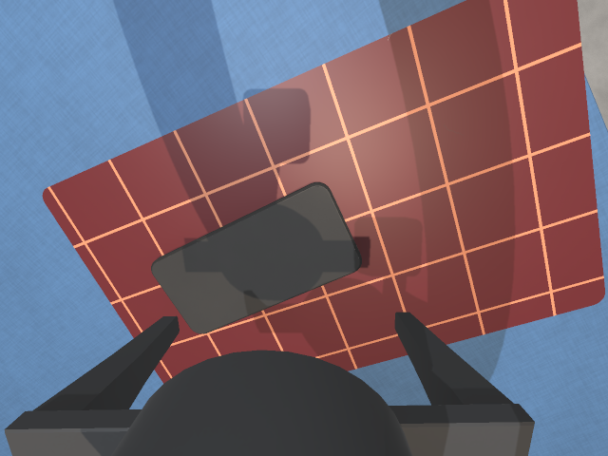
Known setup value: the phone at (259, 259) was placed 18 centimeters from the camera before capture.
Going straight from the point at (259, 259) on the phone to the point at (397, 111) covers 12 centimeters.
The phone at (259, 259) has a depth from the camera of 18 centimeters.
